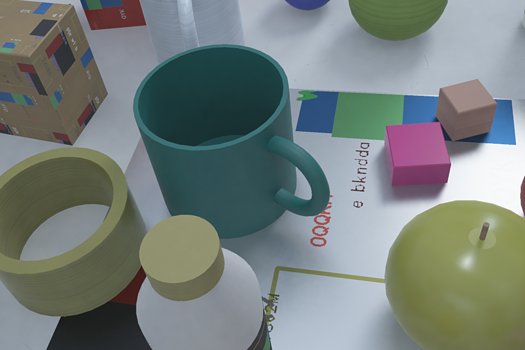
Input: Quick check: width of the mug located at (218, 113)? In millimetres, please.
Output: roughly 85 mm
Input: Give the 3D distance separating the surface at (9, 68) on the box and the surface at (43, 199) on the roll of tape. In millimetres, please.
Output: roughly 92 mm
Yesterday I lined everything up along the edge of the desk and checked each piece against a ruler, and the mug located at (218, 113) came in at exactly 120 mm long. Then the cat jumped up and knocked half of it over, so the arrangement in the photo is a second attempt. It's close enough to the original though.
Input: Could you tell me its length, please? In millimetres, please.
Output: 120 mm
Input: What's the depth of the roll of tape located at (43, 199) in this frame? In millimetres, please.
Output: roughly 388 mm
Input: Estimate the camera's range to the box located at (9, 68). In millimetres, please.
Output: roughly 397 mm
